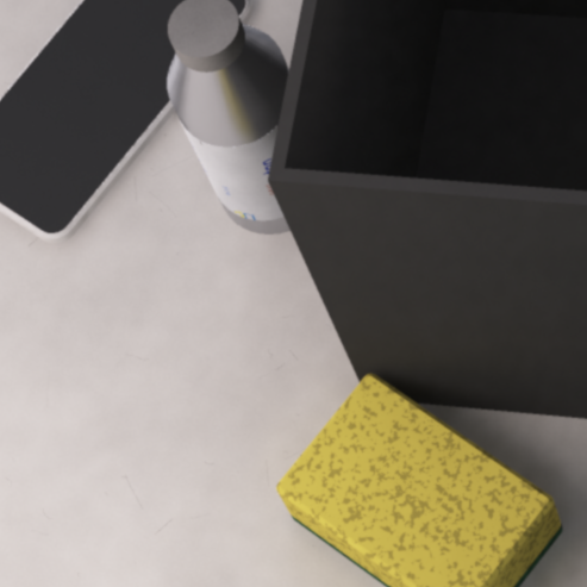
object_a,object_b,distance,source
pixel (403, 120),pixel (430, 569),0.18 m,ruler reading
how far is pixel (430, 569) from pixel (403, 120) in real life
0.18 m

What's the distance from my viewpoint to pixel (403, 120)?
1.12 m

